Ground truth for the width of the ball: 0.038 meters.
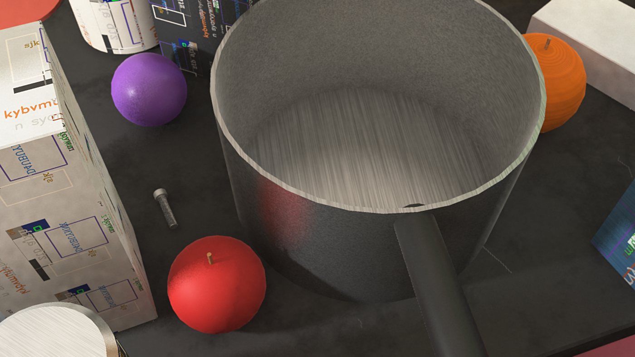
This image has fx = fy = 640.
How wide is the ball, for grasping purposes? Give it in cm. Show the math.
Actual size = 3.8 cm, as given
No estimate is needed, so the answer is 3.8 cm.
